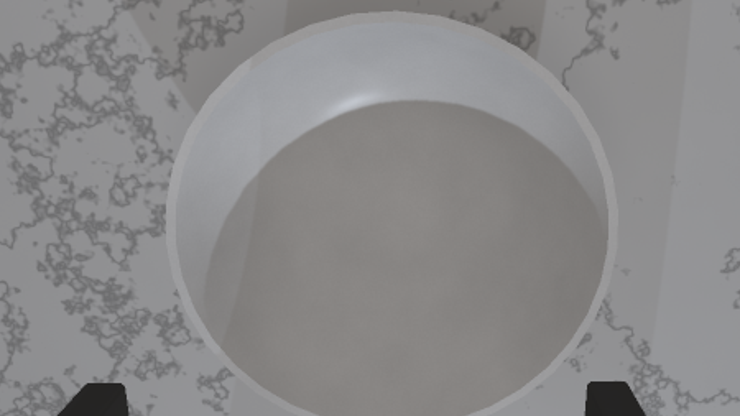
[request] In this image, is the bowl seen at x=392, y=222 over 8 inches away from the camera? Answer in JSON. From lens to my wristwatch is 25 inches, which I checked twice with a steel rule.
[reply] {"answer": true}
